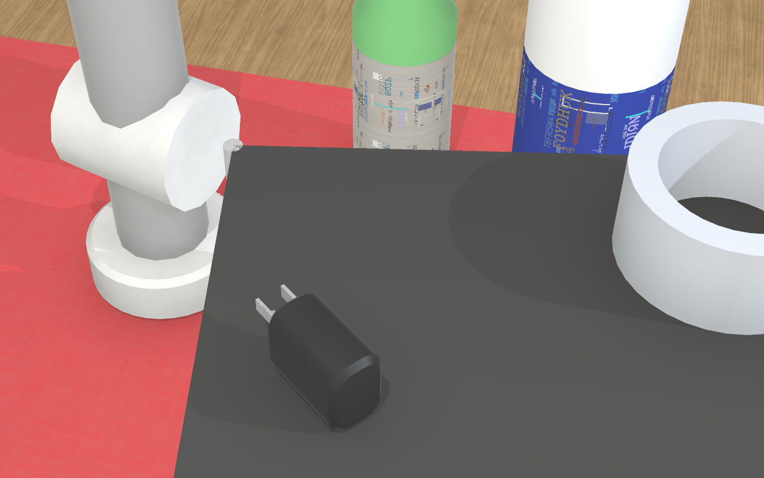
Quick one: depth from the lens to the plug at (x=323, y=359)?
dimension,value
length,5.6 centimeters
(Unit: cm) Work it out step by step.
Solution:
Actual size = 5.6 cm (as stated)
Opposite edges: (278, 309), (372, 411)
Size in the image = √((372 - 278)² + (411 - 309)²) = 139 px
Focal length ≈ 1200 px
Depth = focal length × actual size / size in the image = 1200 × 5.6 / 139 = 48.3 cm
